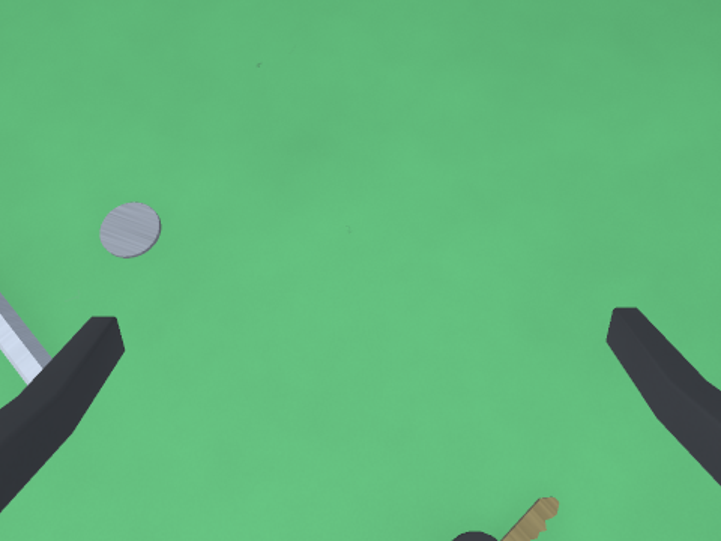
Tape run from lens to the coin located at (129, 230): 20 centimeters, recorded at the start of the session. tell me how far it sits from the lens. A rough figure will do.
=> 20 centimeters
